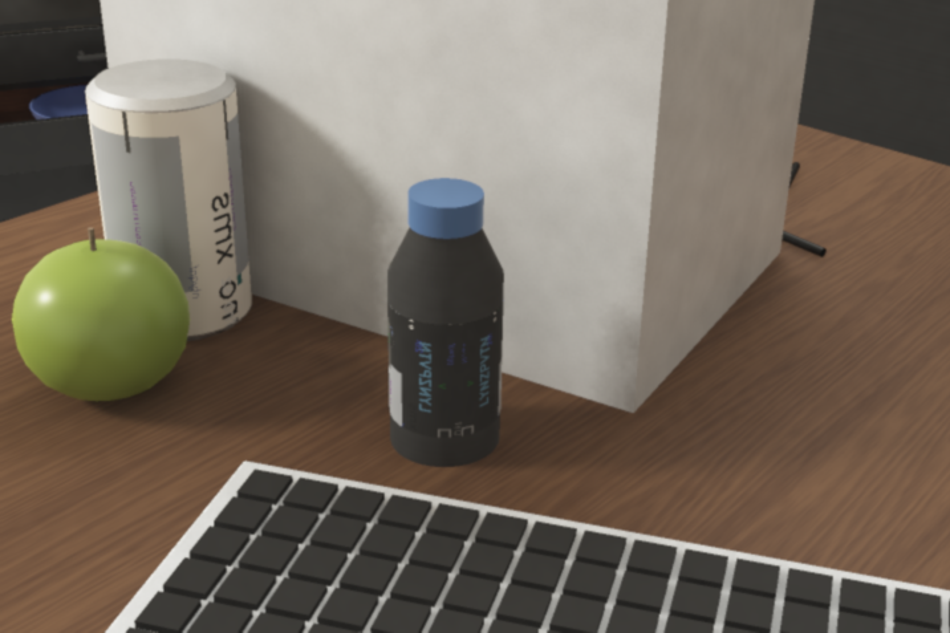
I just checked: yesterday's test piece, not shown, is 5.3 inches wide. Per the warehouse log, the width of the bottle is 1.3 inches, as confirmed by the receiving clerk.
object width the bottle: 1.3 inches.
